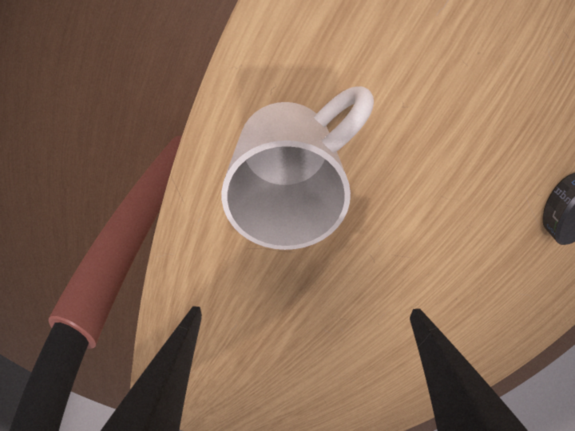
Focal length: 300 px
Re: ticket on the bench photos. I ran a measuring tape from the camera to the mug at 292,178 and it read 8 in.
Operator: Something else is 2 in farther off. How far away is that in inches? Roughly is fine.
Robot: 10
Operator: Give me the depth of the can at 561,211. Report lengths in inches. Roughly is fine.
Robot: 8
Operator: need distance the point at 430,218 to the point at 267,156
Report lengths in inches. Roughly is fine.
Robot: 6
